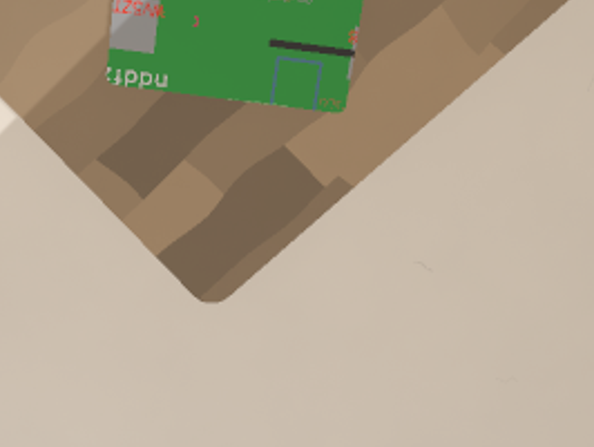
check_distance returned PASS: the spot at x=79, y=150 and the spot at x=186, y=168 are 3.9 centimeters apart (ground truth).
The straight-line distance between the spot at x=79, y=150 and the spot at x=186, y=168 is 3.9 centimeters.
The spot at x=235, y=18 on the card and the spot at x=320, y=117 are 4.6 centimeters apart.
